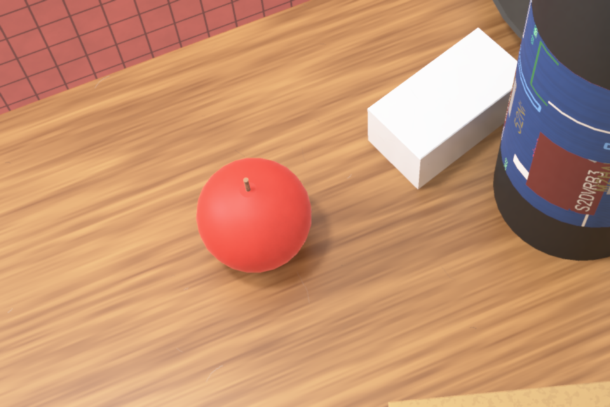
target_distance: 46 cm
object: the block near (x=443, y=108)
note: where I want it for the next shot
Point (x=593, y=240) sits 50.7 cm from the camera.
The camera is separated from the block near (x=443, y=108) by 53.8 cm.
